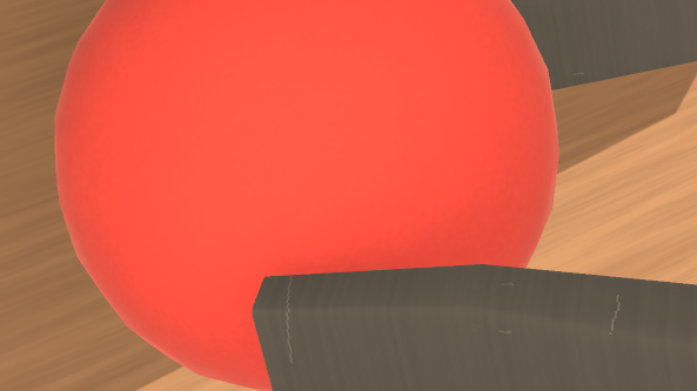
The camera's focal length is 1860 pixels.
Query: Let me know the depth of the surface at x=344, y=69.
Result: ~21.2 centimetres
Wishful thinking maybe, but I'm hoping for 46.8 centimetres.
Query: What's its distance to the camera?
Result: ~21.2 centimetres
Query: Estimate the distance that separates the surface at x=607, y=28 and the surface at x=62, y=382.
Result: ~10.1 centimetres
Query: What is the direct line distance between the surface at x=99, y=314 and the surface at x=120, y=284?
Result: ~6.5 centimetres
